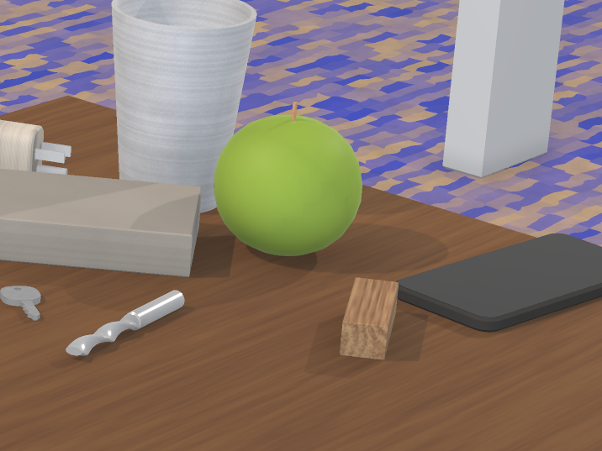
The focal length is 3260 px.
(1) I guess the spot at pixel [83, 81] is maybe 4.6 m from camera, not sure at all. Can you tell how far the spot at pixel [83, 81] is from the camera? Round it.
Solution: Around 4.9 m.
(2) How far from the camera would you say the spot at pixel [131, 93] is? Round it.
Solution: Around 1.9 m.
